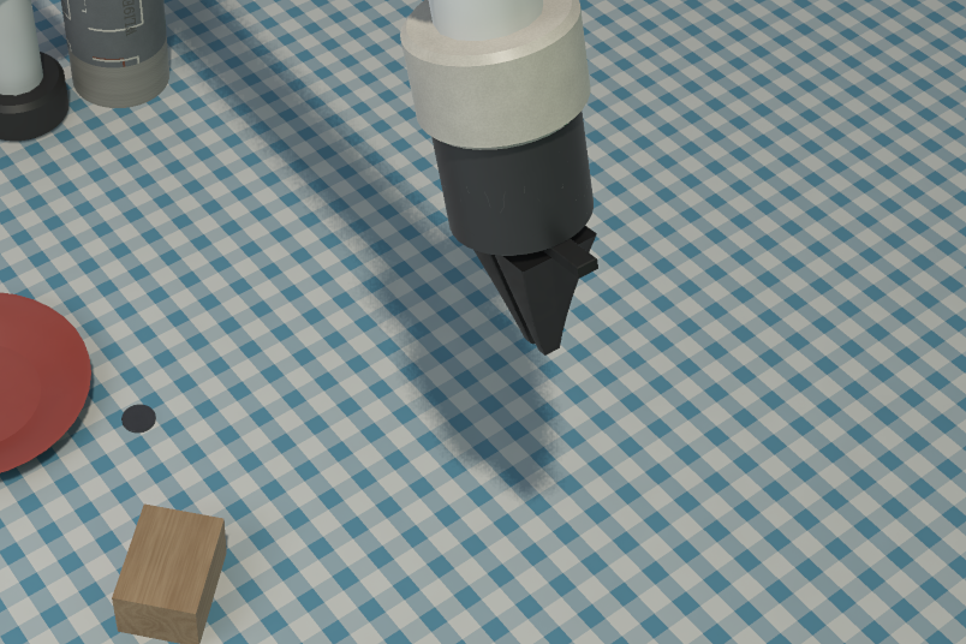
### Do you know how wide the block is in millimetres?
54 mm

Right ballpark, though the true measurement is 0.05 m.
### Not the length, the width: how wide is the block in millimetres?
50 mm

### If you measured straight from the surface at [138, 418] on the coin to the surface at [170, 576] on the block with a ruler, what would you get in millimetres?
133 mm

